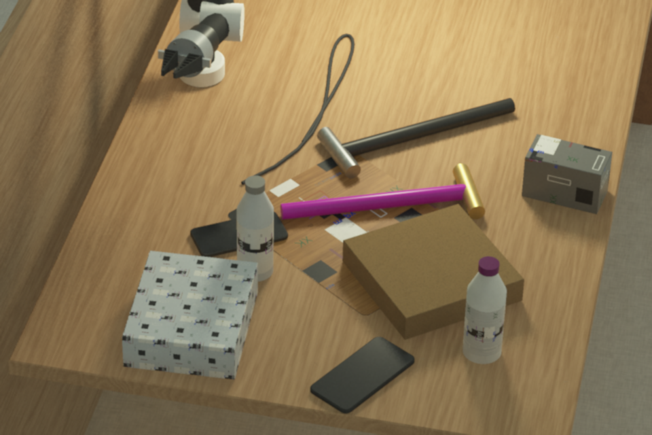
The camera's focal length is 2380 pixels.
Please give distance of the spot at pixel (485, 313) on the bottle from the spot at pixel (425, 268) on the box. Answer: 0.6 feet.
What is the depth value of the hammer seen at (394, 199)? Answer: 12.3 feet.
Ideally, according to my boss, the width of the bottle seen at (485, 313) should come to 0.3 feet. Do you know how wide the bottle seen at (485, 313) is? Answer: 0.2 feet.
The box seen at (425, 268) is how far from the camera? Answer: 11.8 feet.
